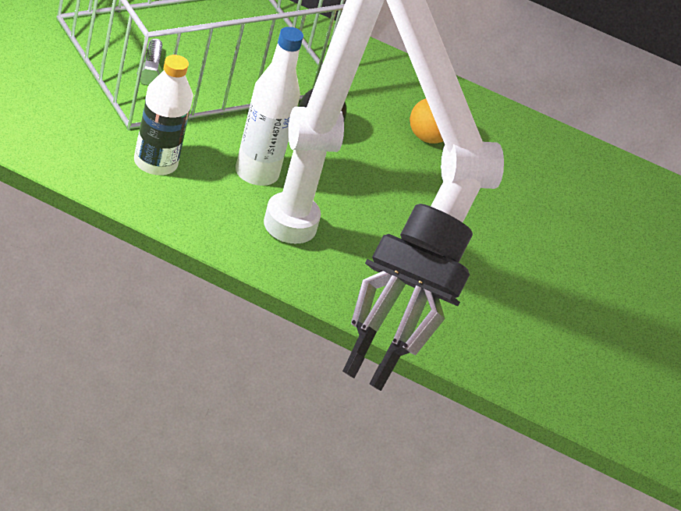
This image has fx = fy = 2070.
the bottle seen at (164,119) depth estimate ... 2.67 metres
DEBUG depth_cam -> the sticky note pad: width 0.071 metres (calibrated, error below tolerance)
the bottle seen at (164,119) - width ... 0.06 metres
